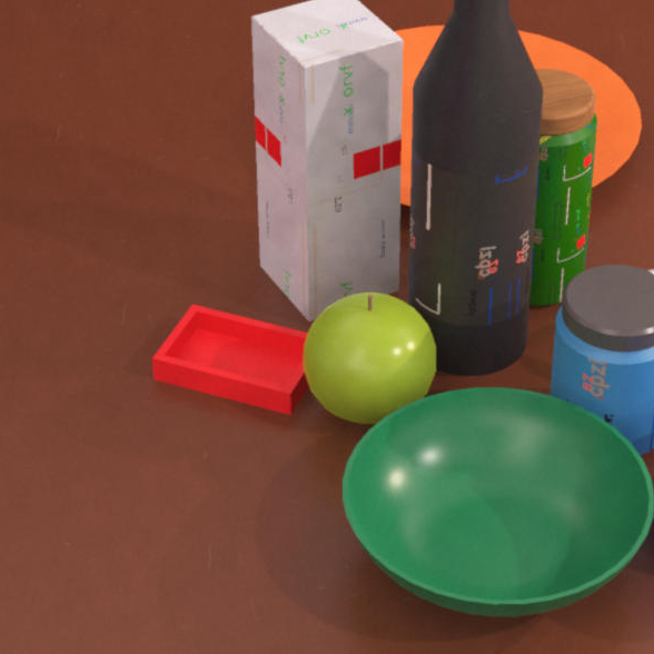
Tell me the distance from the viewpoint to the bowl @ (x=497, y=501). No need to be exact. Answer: 112 cm.
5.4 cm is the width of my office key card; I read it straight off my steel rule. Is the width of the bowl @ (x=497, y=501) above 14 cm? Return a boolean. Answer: True
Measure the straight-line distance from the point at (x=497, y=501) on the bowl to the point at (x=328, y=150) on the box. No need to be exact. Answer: 24 cm.
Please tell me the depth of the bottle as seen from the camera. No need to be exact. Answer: 113 cm.
